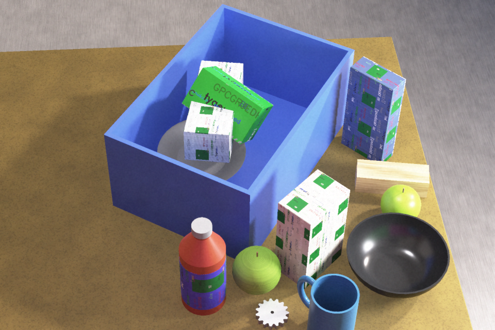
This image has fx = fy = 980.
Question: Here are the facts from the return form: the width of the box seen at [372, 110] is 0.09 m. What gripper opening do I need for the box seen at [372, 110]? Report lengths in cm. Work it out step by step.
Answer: Real span = 9.0 cm (given)
No estimate is needed, so the answer is 9.0 cm.
